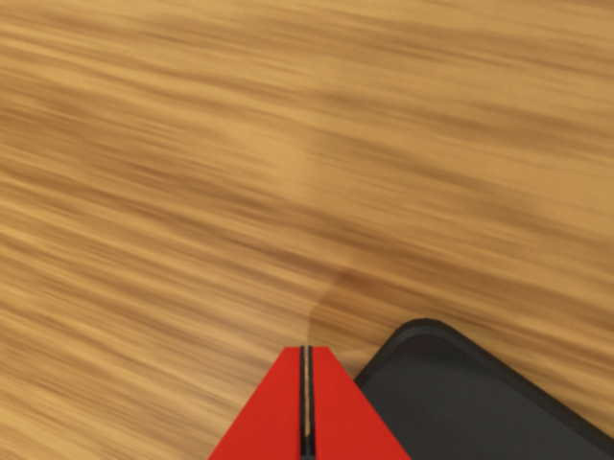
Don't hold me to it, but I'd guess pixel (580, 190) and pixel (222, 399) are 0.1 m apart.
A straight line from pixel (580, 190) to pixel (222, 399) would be 0.12 m long.
